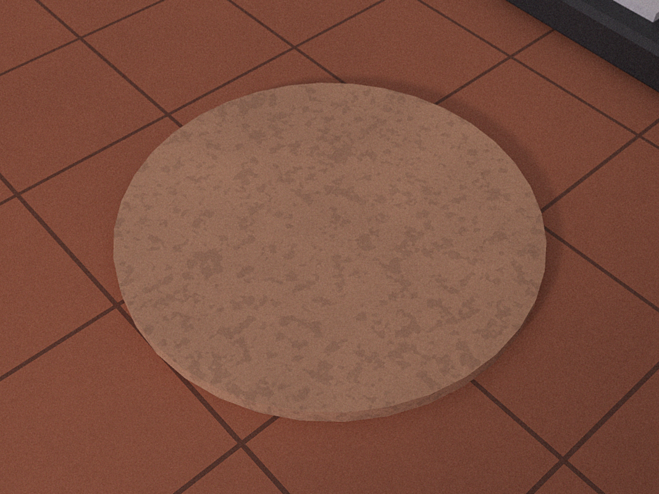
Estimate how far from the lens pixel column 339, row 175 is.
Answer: Approx. 21.5 centimetres
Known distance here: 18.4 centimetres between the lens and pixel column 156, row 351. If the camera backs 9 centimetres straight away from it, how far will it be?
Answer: 27.4 centimetres
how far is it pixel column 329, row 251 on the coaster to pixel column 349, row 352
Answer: Approx. 2.8 centimetres
